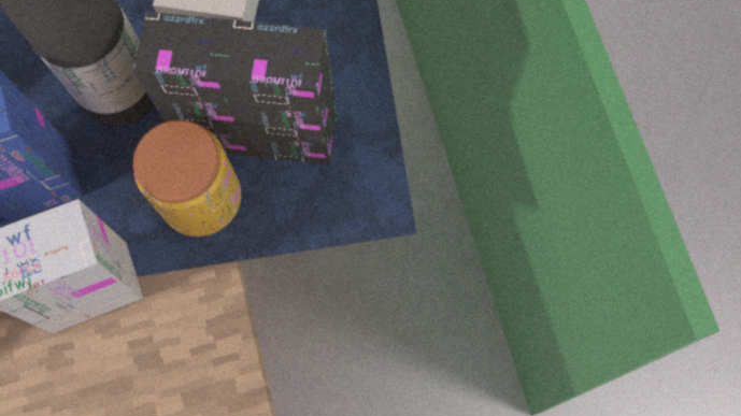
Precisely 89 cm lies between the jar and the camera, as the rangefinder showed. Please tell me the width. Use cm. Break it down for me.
Distance = 89.0 cm (from the question)
Edges: (146, 198), (227, 158)
Span in the image = sqrt((227 - 146)^2 + (198 - 158)^2) = 90 px
Focal length ≈ 940 px
True span = distance * span in the image / focal length = 89.0 * 90 / 940 = 8.5 cm
